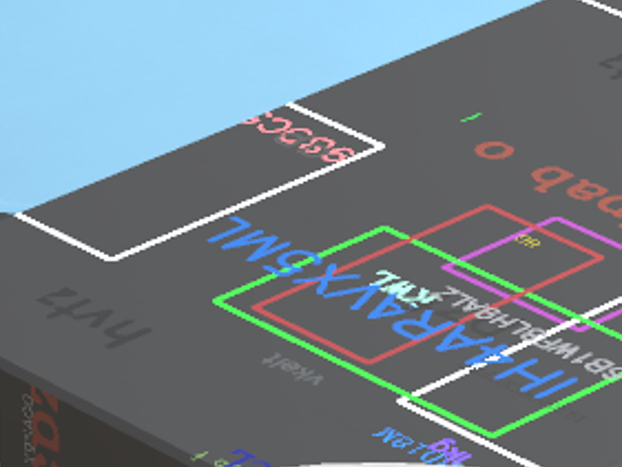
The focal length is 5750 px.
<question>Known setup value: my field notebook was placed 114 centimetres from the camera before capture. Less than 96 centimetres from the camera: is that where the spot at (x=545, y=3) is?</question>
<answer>yes</answer>
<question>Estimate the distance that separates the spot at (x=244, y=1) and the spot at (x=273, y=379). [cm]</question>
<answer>23</answer>
